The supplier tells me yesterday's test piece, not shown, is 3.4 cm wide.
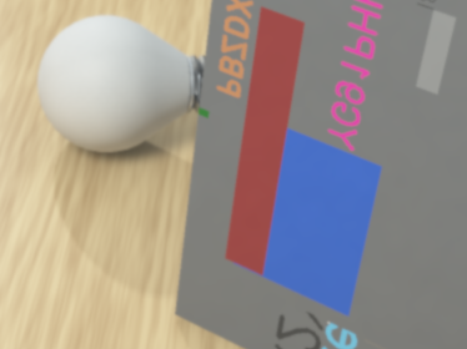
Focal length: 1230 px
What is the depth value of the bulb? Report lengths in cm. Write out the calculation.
Real span ~ 3.3 cm
Opposite edges: (45, 54), (177, 117)
Apparent span = sqrt((177 - 45)**2 + (117 - 54)**2) = 146 px
Depth = focal length * real span / apparent span = 1230 * 3.3 / 146 = 27.8 cm
